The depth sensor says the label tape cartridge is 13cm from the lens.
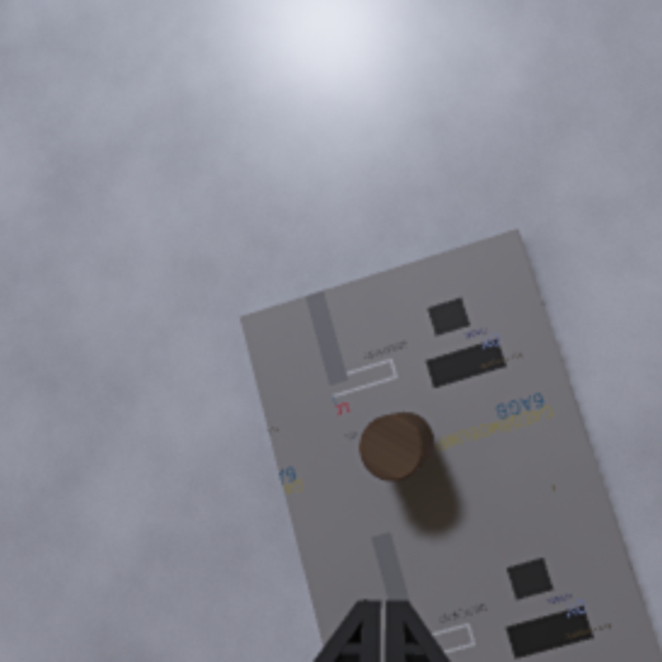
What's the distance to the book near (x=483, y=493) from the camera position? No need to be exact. 33cm
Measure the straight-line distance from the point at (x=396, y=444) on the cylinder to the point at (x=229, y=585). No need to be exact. 11cm
